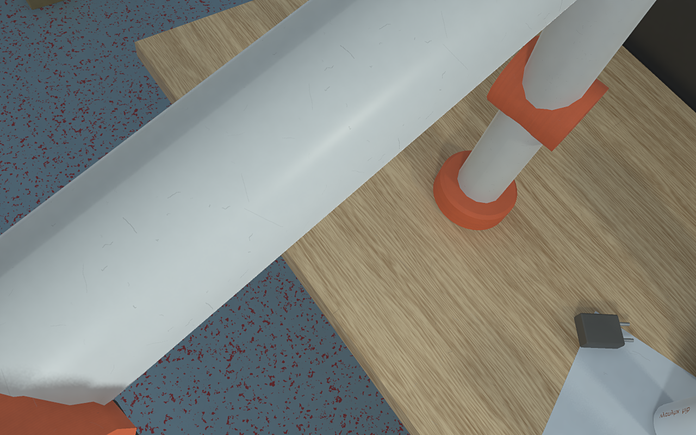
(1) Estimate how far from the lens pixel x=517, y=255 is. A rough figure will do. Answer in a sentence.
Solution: The camera is 68 centimetres from pixel x=517, y=255.
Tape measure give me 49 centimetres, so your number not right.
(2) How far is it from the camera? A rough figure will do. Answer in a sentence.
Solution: It's 49 centimetres.
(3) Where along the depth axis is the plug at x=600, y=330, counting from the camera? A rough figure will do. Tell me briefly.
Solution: 46 centimetres from the camera.
